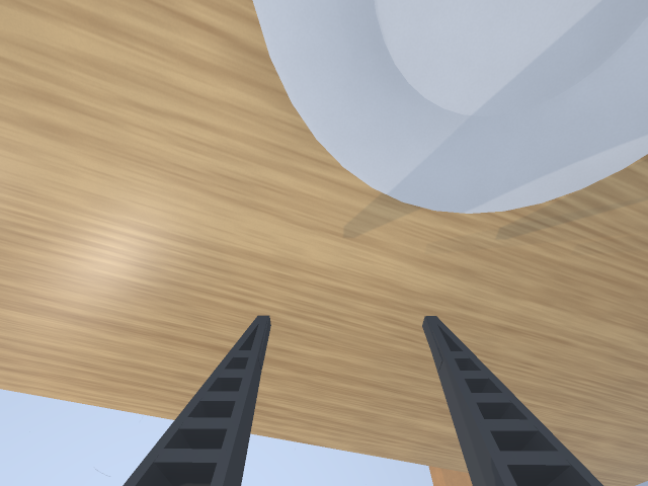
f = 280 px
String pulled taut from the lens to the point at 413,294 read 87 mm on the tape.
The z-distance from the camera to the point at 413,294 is 87 mm.
